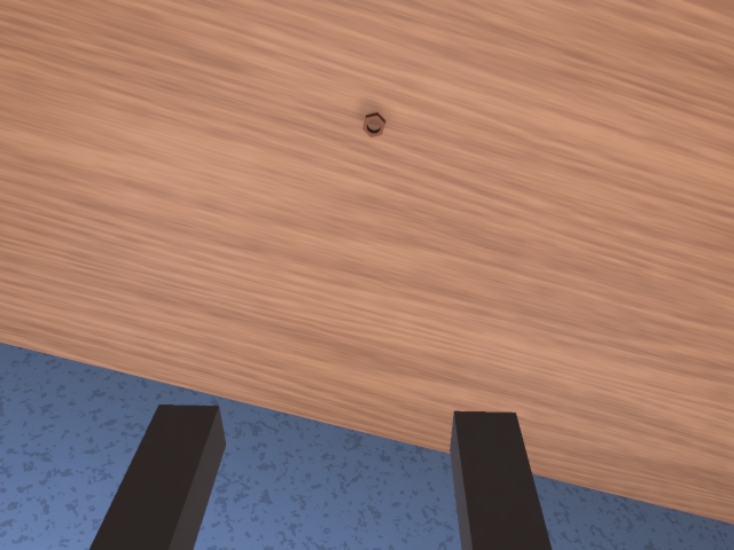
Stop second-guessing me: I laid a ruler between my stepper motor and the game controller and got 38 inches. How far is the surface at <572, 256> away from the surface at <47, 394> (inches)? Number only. 26
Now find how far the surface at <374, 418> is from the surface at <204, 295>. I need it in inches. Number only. 7.3
